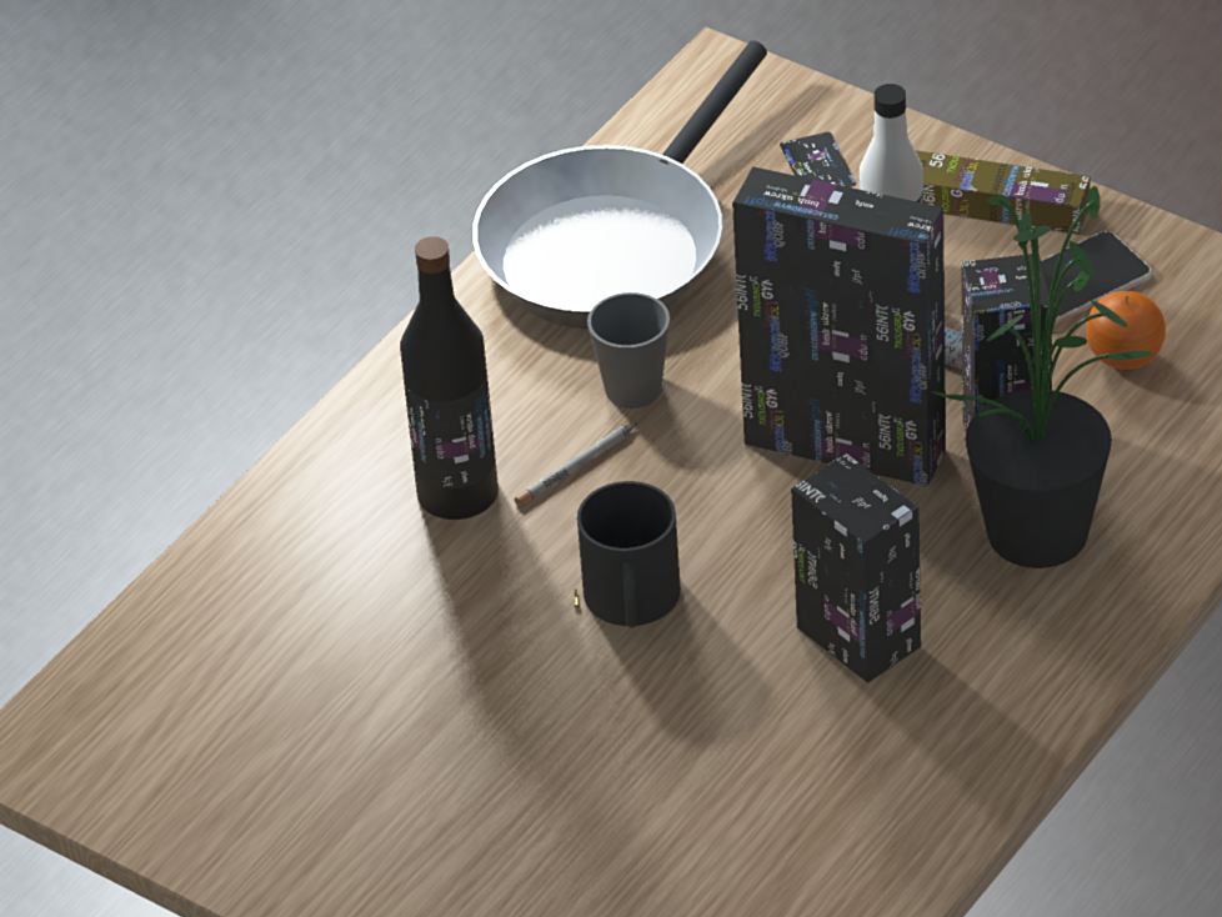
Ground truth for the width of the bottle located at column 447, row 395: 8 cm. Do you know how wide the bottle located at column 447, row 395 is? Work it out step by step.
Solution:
Actual size = 8.0 cm, as given
Answer: 8.0 cm
